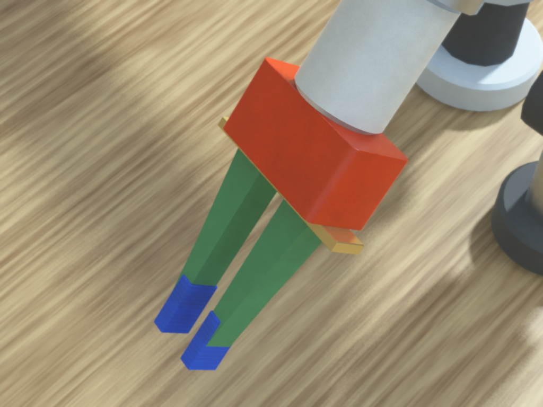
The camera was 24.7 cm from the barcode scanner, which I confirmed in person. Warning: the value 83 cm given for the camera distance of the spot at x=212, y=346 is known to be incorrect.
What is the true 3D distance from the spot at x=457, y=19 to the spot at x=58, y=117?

35.7 cm

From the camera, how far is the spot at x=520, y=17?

105.7 cm

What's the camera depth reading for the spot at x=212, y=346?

60.5 cm

